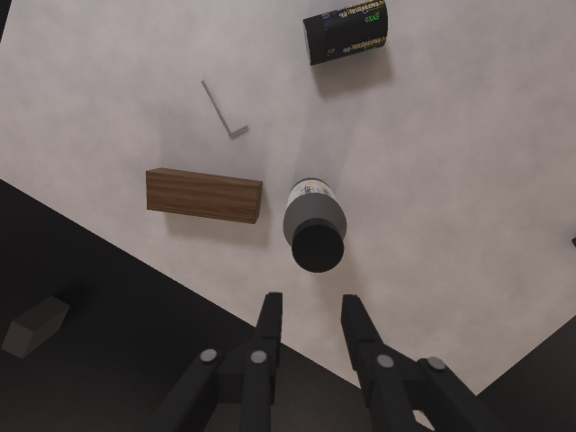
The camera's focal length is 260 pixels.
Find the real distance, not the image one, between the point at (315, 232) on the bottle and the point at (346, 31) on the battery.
As the crow flies, the point at (315, 232) on the bottle to the point at (346, 31) on the battery is 16.1 cm.
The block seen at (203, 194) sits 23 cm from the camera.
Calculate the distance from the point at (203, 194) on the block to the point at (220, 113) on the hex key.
As the crow flies, the point at (203, 194) on the block to the point at (220, 113) on the hex key is 7.4 cm.
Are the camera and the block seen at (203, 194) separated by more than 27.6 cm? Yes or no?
No.
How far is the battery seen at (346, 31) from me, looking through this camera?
The camera sees the battery seen at (346, 31) at a depth of 18.6 cm.
